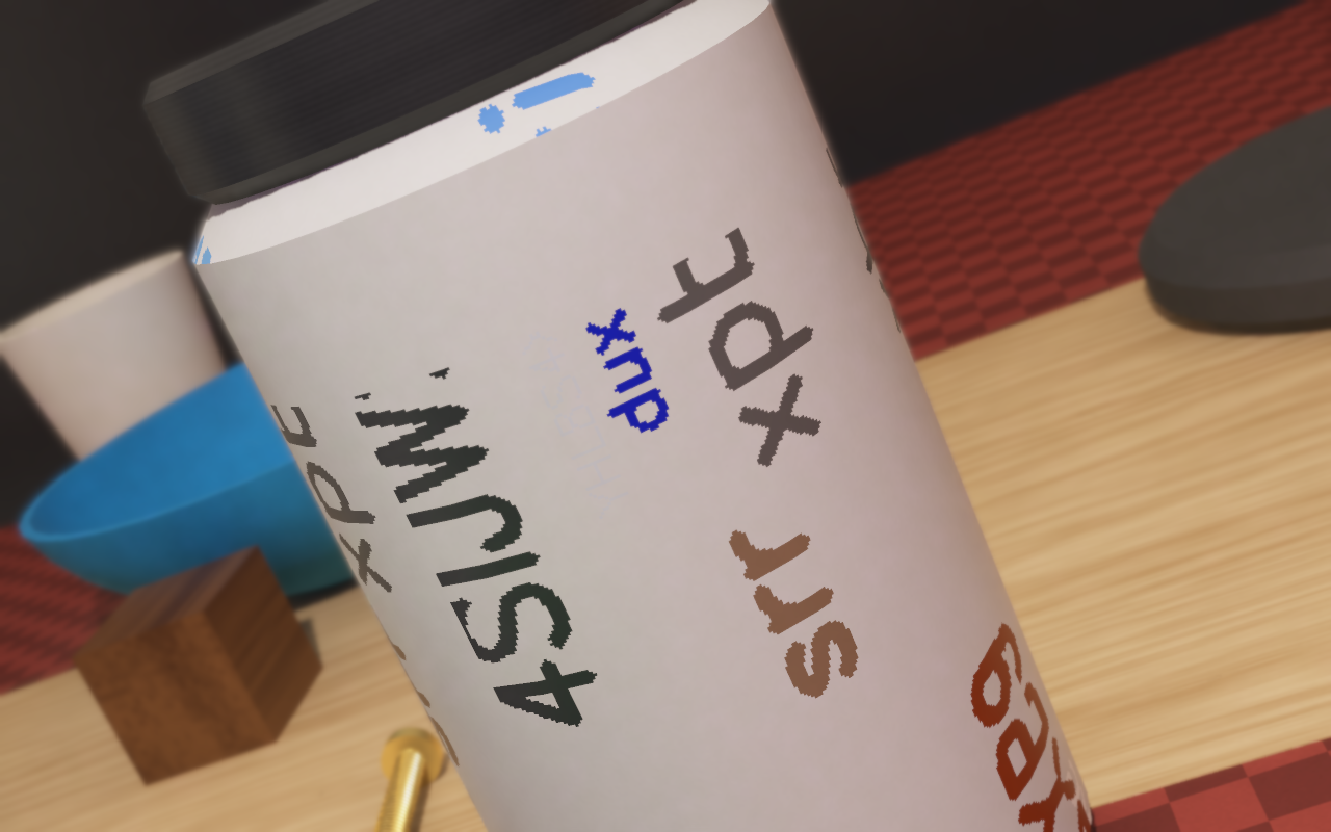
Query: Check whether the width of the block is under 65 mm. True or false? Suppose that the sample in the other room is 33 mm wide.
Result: true
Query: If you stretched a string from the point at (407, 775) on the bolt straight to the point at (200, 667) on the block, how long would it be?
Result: 81 mm
